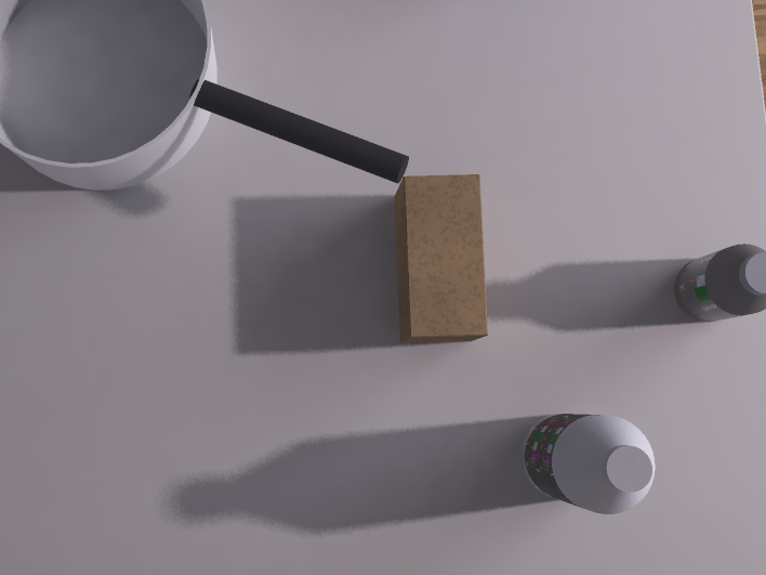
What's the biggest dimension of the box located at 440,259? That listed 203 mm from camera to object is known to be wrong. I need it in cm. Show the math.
Distance from the camera ≈ 92.5 cm
Edge pixels: (437, 176), (444, 341)
Size in the image = √((444 − 437)² + (341 − 176)²) = 165 px
Focal length ≈ 1220 px
Actual size = distance from the camera × size in the image ÷ focal length = 92.5 × 165 ÷ 1220 = 12.5 cm
